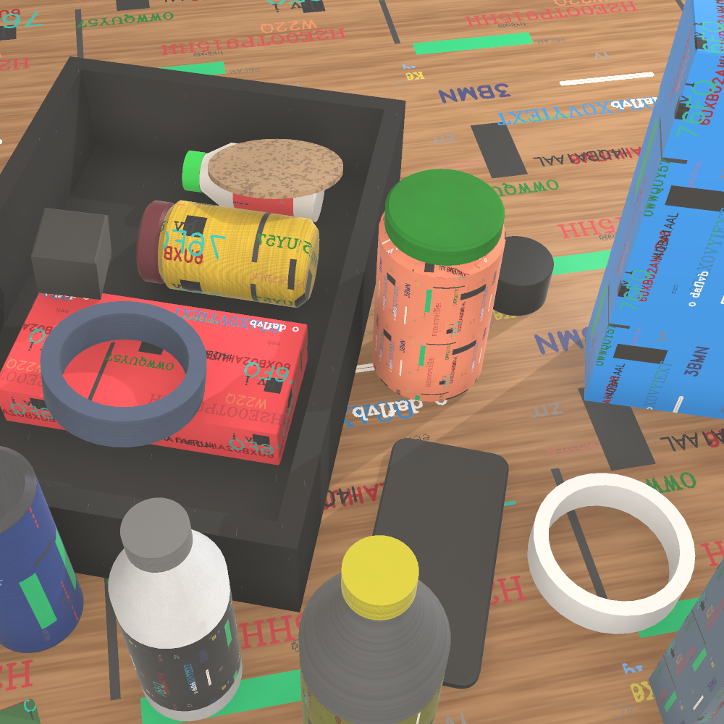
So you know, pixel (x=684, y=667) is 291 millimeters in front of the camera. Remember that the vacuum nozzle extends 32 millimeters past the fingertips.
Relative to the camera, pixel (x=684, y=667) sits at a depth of 291 millimeters.
